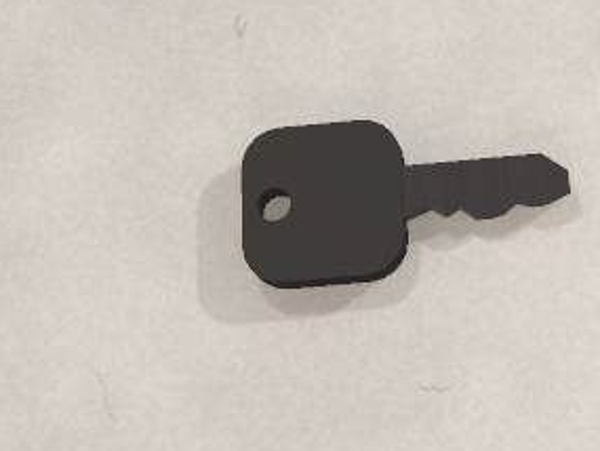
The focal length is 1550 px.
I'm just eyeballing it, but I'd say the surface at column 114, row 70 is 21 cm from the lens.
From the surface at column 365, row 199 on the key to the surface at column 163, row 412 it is 3.3 cm.
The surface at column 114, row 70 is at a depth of 19.6 cm.
